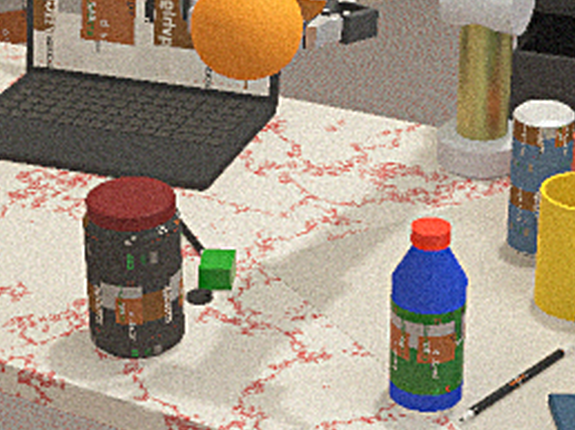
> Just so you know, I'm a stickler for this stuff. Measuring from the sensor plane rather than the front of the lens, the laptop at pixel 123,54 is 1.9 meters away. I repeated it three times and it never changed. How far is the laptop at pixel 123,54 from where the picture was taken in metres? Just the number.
1.9
